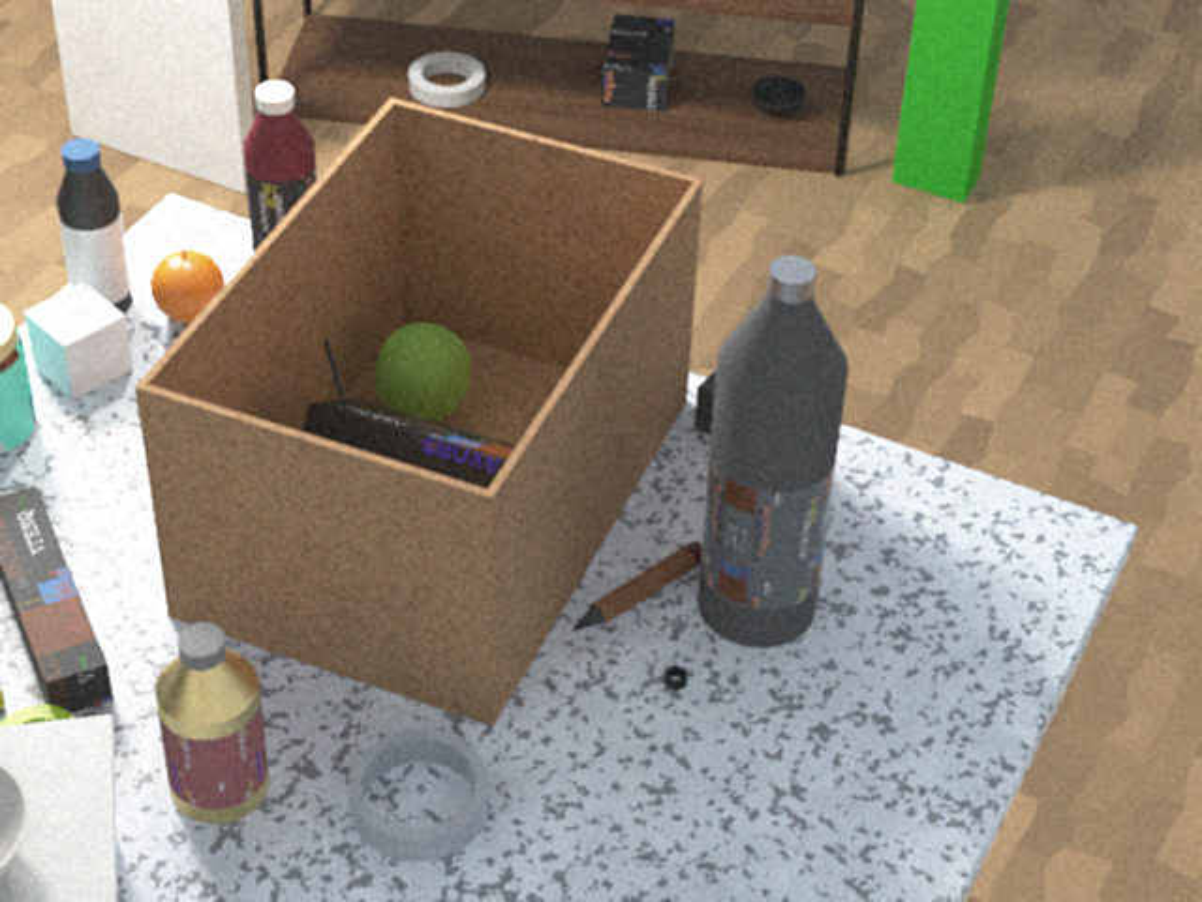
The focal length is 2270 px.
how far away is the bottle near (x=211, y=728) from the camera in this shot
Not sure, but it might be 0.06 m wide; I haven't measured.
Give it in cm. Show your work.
True size ≈ 6.4 cm
Edge pixels: (161, 729), (262, 716)
Apparent size = √((262 - 161)² + (729 - 716)²) = 102 px
Depth = focal length · true size / apparent size = 2270 · 6.4 / 102 = 142.4 cm
